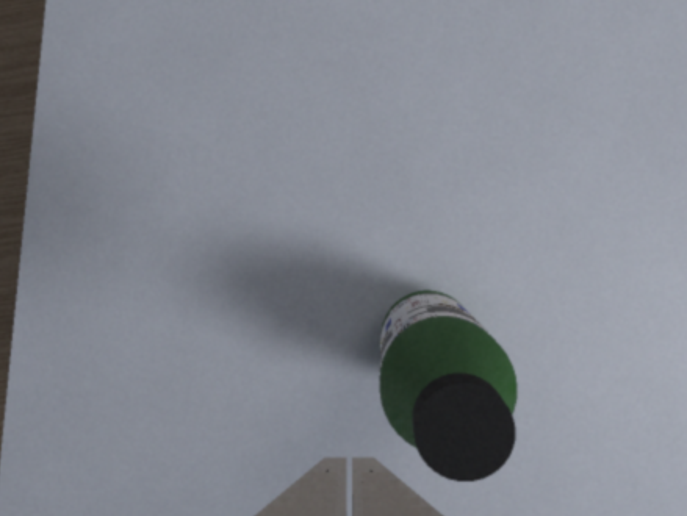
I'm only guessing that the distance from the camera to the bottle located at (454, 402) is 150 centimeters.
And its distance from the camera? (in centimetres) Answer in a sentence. The bottle located at (454, 402) has a depth from the camera of 18.9 cm.
